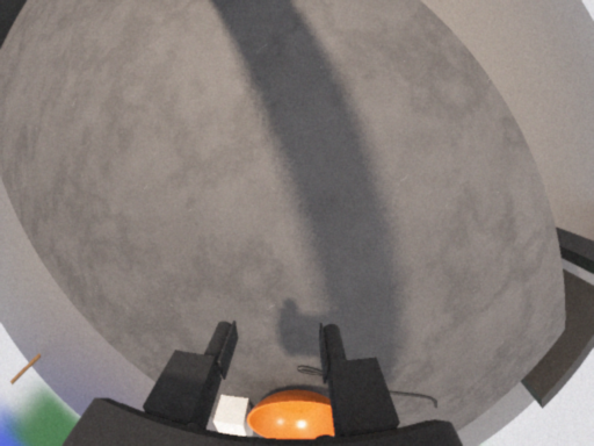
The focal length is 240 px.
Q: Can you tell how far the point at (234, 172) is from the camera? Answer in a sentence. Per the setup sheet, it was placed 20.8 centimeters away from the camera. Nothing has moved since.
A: The camera is separated from the point at (234, 172) by 20.8 centimeters.
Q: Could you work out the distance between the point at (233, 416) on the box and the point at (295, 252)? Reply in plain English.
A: Straight-line distance, the point at (233, 416) on the box to the point at (295, 252): 26.1 centimeters.
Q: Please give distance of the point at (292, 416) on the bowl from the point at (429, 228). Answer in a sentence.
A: From the point at (292, 416) on the bowl to the point at (429, 228) it is 34 centimeters.
